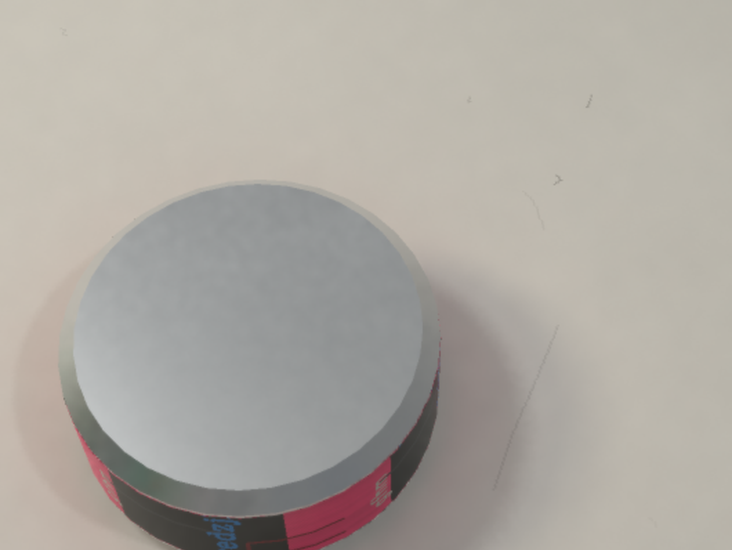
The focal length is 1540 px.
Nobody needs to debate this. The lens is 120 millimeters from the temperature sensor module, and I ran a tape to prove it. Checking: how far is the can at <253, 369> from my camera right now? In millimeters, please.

336 millimeters

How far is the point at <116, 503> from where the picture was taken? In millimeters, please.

351 millimeters

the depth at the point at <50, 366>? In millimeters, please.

377 millimeters

